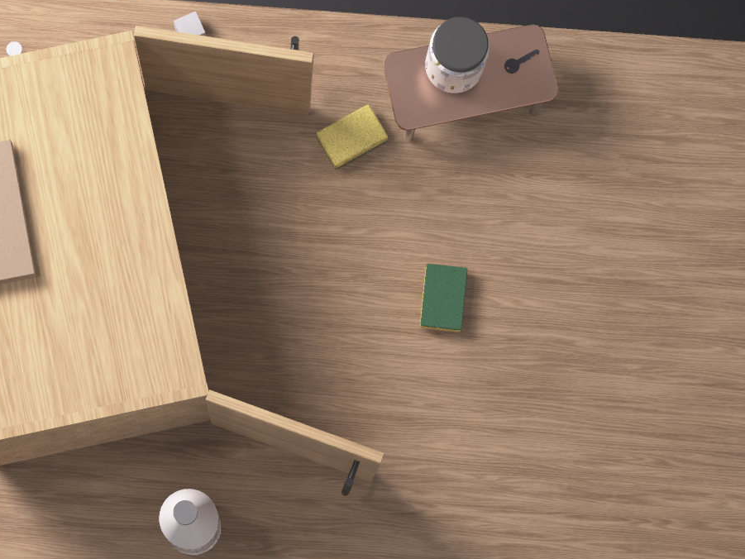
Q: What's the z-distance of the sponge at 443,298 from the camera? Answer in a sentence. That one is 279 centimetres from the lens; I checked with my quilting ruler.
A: Relative to the camera, the sponge at 443,298 sits at a depth of 279 centimetres.
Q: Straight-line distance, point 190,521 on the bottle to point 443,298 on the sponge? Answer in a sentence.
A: The direct distance between point 190,521 on the bottle and point 443,298 on the sponge works out to 49 centimetres.
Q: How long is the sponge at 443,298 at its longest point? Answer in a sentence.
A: The true length of the sponge at 443,298, not its pixel size, is 8 centimetres.
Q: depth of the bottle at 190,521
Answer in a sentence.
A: The z-distance from the camera to the bottle at 190,521 is 250 centimetres.
